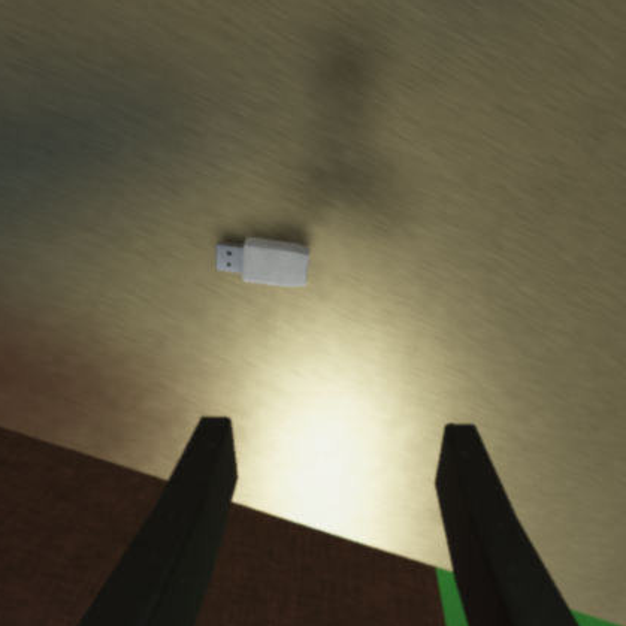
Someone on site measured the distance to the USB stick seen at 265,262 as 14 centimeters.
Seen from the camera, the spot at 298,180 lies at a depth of 13.2 centimeters.
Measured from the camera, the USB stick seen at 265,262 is 14 centimeters away.
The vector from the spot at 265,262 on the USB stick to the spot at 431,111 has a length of 6.8 centimeters.
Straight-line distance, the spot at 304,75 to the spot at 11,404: 17.4 centimeters.
